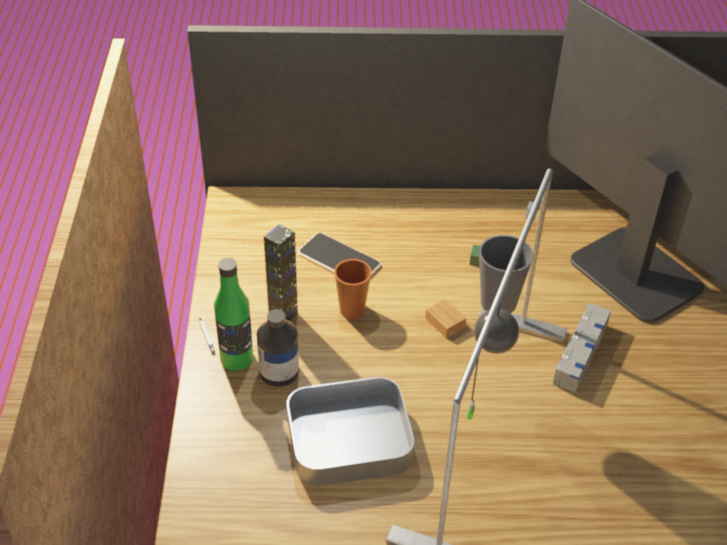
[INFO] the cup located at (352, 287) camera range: 1.9 m
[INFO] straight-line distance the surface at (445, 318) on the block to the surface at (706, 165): 0.5 m
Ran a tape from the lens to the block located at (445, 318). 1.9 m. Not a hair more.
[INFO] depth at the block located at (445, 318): 1.9 m
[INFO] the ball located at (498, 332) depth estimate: 1.5 m
